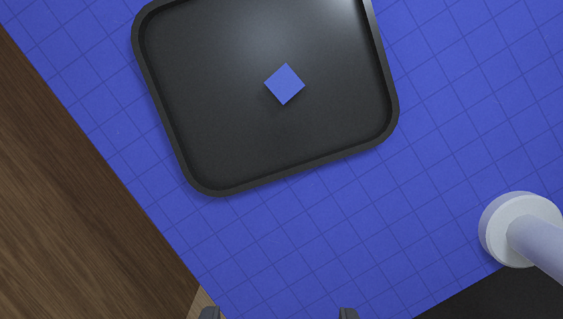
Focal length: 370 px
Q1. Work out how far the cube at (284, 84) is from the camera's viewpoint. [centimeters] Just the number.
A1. 37.8

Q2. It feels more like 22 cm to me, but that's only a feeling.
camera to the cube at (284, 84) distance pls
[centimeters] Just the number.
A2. 37.8

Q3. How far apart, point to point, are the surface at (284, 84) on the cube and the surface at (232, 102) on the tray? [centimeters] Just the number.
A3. 6.9

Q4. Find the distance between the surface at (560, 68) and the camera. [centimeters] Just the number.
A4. 40.7

